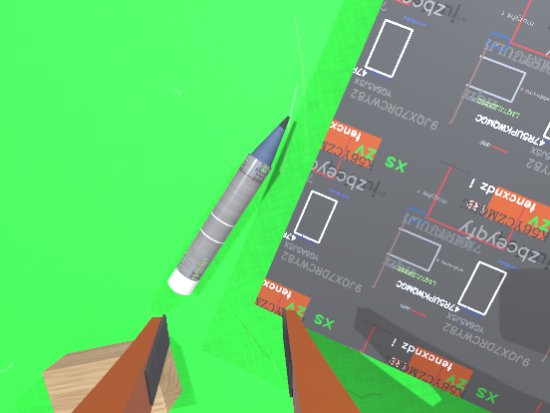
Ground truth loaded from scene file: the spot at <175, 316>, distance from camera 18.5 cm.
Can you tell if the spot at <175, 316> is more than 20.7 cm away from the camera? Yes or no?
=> no
